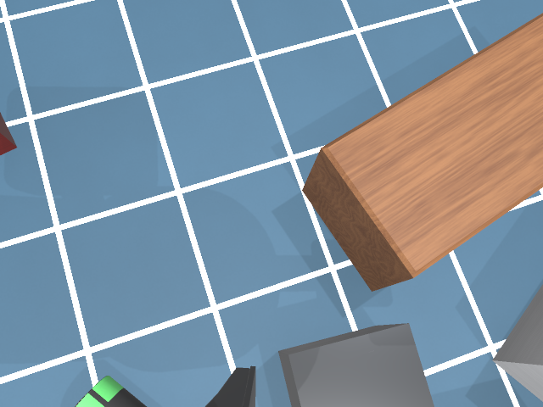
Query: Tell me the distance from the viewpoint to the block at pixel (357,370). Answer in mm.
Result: 165
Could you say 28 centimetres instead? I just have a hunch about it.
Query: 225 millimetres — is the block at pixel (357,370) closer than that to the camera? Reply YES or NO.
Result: YES
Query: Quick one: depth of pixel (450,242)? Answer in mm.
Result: 166
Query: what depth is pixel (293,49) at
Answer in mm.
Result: 243
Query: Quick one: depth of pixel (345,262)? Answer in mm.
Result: 218
